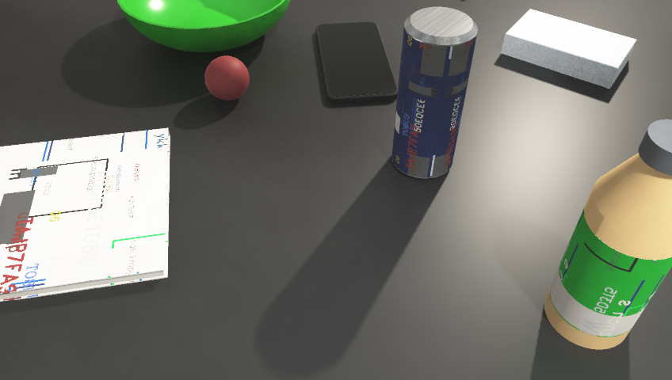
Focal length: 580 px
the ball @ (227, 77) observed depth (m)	0.544
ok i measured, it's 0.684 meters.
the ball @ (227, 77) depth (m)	0.684
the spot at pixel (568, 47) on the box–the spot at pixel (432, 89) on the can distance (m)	0.322
